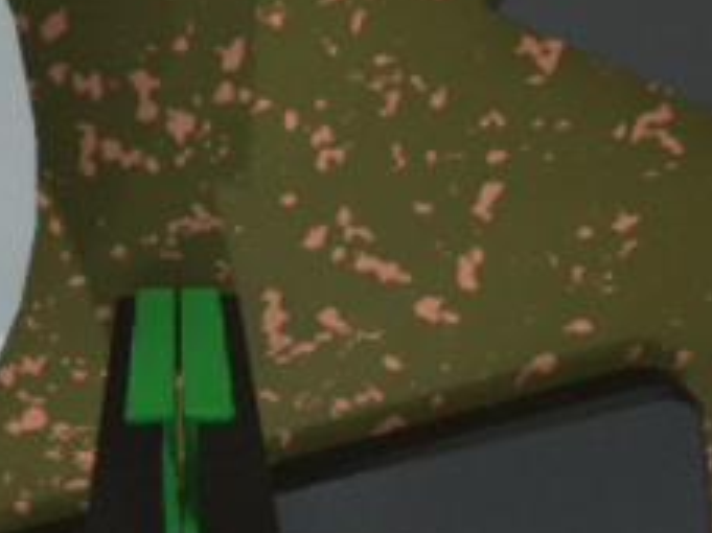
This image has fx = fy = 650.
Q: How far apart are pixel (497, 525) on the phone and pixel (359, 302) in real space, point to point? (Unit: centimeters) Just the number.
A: 5.5
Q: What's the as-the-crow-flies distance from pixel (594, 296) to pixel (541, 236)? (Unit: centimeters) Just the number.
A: 1.7
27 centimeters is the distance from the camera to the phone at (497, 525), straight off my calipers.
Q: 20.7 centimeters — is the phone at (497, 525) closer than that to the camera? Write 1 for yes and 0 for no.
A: 0
